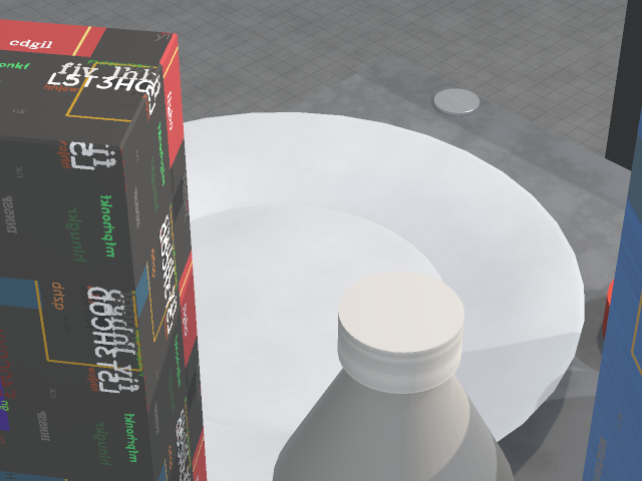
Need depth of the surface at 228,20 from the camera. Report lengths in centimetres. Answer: 255.3 centimetres
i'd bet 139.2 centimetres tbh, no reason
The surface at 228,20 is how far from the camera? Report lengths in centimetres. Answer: 255.3 centimetres
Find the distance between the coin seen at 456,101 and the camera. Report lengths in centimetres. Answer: 78 centimetres
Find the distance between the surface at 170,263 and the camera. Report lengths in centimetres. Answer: 42 centimetres
